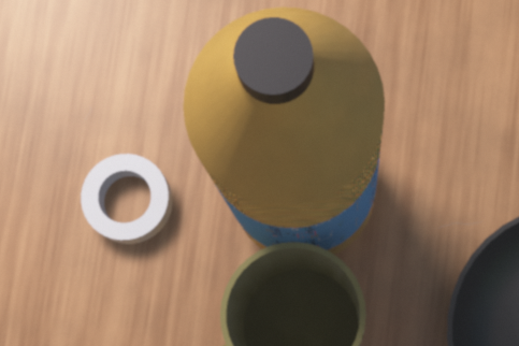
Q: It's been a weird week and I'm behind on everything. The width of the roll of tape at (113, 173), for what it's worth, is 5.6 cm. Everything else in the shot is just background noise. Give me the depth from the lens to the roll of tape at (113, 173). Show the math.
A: Physical size = 5.6 cm (given)
Edge pixels: (94, 166), (158, 231)
Size in pixels = sqrt((158 - 94)^2 + (231 - 166)^2) = 91 px
Focal length ≈ 1270 px
Depth = focal length * physical size / size in pixels = 1270 * 5.6 / 91 = 78.2 cm
